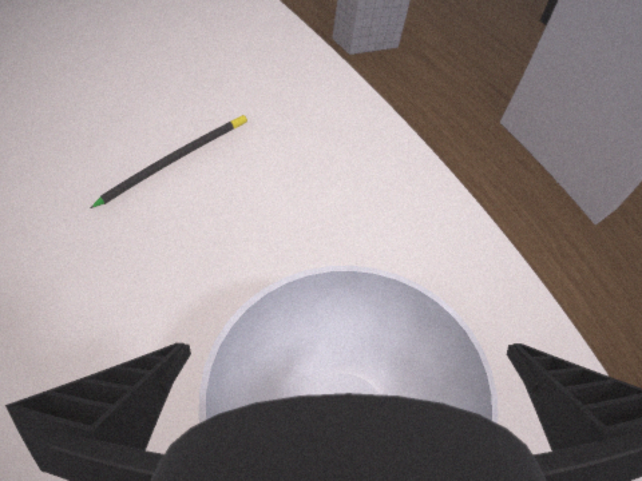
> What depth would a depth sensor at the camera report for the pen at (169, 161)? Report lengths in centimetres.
It's about 28.1 cm away.
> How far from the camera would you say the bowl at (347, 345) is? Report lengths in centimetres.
It's roughly 21 cm from the lens.
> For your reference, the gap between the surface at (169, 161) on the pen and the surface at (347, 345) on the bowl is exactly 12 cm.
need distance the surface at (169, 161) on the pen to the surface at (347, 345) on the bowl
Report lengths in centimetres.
I'll go with the given 12 cm.
